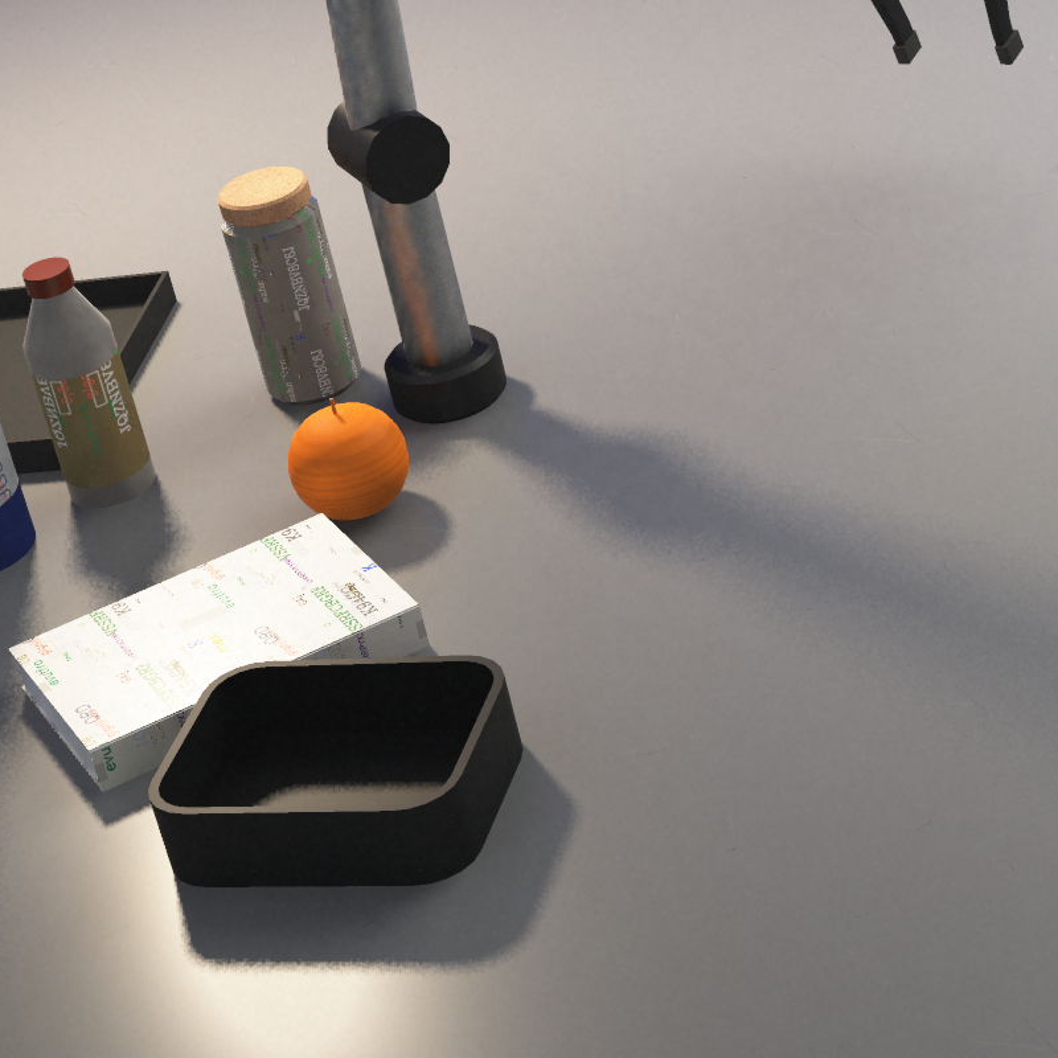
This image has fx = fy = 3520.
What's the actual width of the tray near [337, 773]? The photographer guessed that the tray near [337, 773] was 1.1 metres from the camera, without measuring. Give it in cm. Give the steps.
Depth: about 185.5 cm
Edges: (152, 779), (515, 767)
Size in the image = sqrt((515 - 152)^2 + (779 - 767)^2) = 363 px
Real size = depth * size in the image / focal length = 185.5 * 363 / 3520 = 19.1 cm
